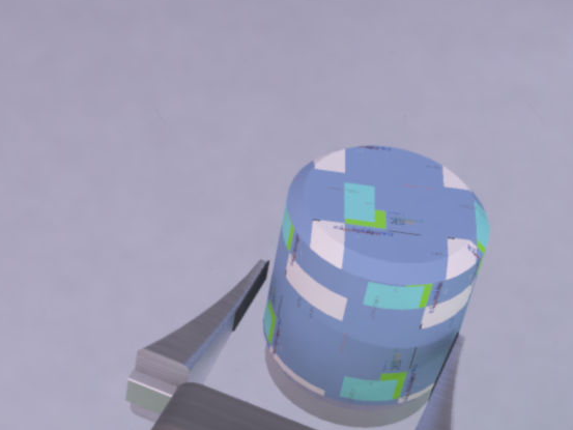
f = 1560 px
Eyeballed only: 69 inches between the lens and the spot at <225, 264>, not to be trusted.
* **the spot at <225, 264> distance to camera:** 76.7 inches
